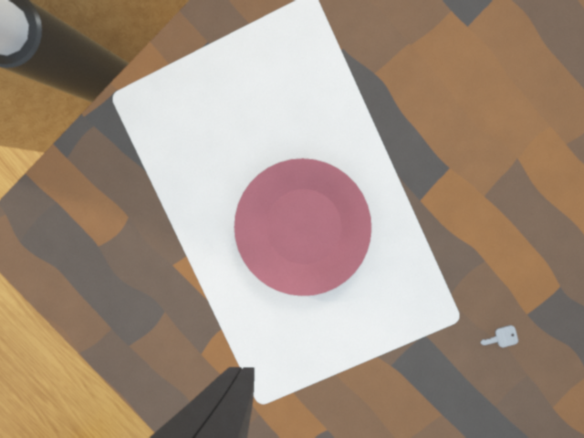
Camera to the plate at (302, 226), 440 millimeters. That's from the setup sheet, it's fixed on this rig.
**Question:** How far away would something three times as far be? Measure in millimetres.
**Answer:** 1320 millimeters

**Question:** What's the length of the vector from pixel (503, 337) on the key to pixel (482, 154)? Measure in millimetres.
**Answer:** 228 millimeters

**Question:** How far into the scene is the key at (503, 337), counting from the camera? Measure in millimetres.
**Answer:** 413 millimeters

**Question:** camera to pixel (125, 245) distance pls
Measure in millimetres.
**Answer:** 479 millimeters

